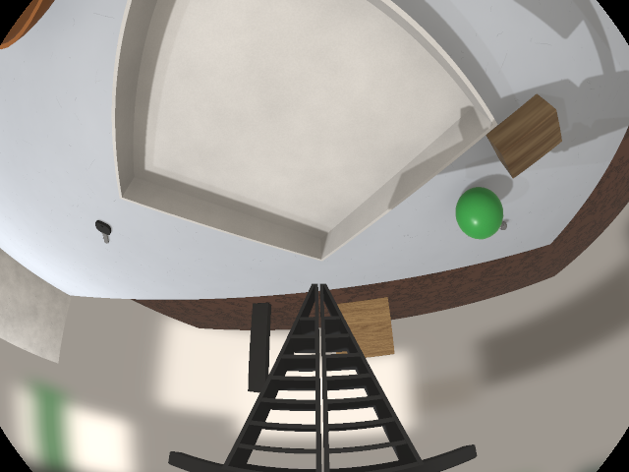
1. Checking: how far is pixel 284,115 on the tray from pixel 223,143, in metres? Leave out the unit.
0.039
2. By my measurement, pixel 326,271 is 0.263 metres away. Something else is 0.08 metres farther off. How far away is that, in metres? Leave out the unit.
0.343
